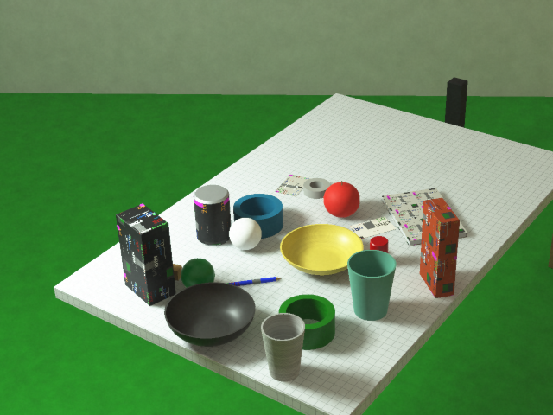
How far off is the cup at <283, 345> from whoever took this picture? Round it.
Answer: The z-distance from the camera to the cup at <283, 345> is 1.7 m.
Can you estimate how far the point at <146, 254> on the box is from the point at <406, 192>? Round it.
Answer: In the real scene, the point at <146, 254> on the box and the point at <406, 192> are separated by 0.7 m, point to point.
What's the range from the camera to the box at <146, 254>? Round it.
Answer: The box at <146, 254> is at a depth of 1.9 m.
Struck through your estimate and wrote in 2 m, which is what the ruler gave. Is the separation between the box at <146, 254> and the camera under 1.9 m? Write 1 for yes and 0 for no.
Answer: 0
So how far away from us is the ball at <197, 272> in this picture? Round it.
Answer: The ball at <197, 272> sits 2.1 m from the camera.
